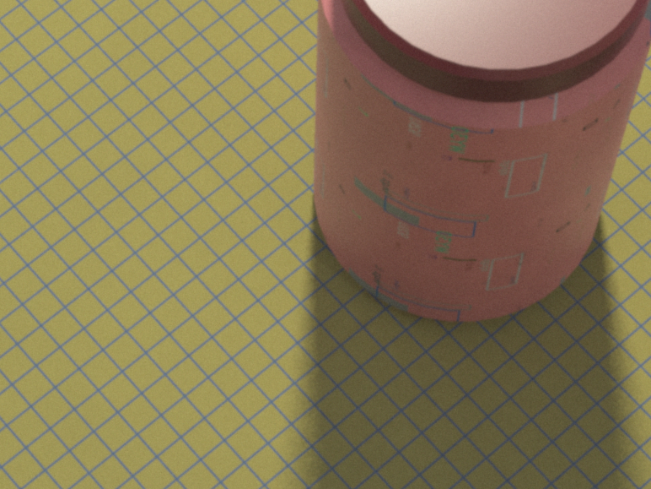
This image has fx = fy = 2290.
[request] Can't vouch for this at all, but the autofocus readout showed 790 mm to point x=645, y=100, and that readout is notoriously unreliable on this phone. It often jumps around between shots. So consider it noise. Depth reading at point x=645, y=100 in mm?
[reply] Close to 695 mm.
